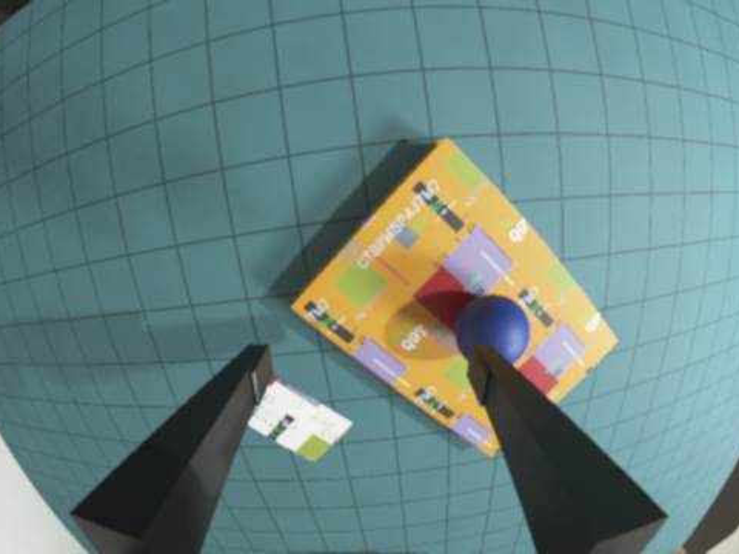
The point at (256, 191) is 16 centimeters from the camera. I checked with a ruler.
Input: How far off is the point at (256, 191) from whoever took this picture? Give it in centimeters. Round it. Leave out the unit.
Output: 16
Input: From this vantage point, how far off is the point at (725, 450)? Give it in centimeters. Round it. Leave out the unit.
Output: 24
